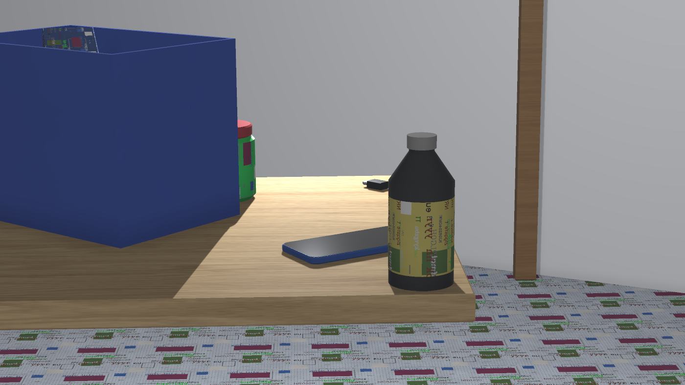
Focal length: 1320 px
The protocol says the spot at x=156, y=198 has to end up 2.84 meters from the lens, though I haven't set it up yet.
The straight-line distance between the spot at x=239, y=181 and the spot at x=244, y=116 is 3.19 meters.
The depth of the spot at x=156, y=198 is 1.52 meters.
